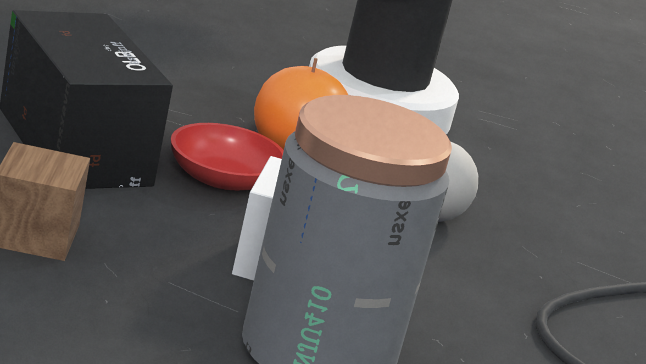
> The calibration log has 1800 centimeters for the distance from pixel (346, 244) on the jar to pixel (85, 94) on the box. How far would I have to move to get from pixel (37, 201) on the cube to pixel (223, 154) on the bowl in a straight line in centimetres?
20.6 centimeters
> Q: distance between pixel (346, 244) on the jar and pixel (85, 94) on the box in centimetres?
That 1800 centimeters doesn't fit this picture. I'd estimate 24.1 centimeters.
